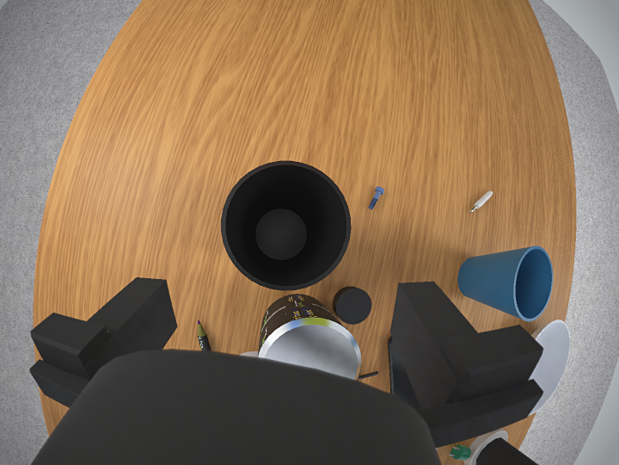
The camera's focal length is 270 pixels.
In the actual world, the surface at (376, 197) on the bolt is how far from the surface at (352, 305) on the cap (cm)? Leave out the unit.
11.8
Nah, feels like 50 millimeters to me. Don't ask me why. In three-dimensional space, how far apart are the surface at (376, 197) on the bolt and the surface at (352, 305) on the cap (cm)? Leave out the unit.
11.8
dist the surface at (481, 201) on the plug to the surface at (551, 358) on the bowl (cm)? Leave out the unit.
33.4
